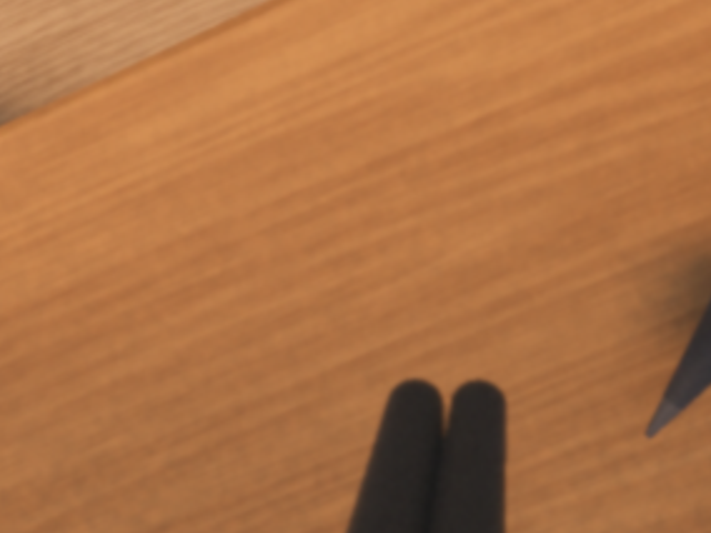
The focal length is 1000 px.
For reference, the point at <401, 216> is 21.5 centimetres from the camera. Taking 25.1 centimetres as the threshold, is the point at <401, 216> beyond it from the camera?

No

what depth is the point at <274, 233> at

22.1 centimetres

